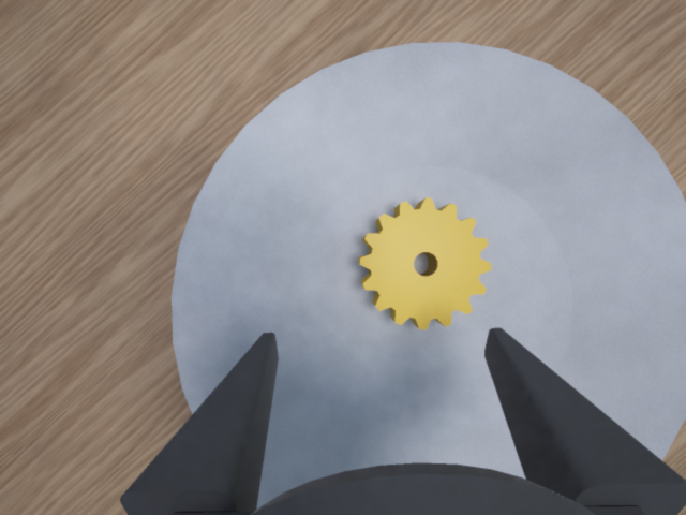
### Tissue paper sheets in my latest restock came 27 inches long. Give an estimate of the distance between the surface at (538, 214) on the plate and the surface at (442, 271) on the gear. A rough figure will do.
2 inches

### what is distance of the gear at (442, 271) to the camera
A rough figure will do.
7 inches

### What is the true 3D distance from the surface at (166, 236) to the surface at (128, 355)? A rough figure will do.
2 inches

